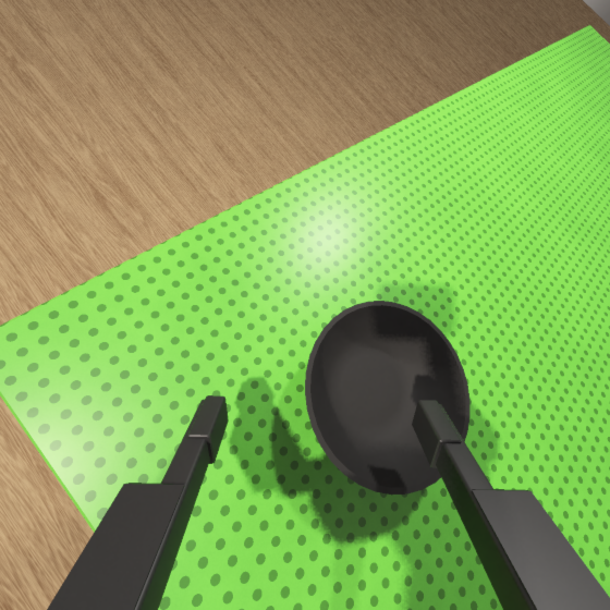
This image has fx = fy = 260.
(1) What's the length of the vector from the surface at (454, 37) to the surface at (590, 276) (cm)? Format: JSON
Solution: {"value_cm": 228.6}
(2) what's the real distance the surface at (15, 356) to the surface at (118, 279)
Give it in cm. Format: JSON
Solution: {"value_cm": 5.9}
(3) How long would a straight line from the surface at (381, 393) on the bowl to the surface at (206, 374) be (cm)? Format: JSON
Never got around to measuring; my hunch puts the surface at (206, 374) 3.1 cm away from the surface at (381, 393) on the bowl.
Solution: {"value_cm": 11}
